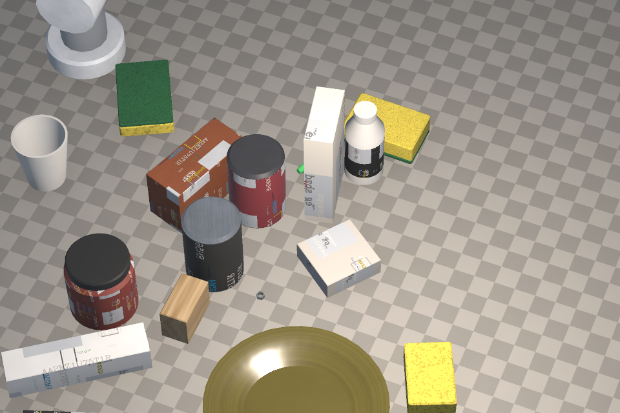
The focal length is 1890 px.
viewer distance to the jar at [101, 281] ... 228 centimeters
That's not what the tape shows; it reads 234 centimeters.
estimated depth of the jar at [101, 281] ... 234 centimeters
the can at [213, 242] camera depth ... 237 centimeters
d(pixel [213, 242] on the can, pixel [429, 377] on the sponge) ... 32 centimeters
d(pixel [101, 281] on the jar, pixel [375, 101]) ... 50 centimeters
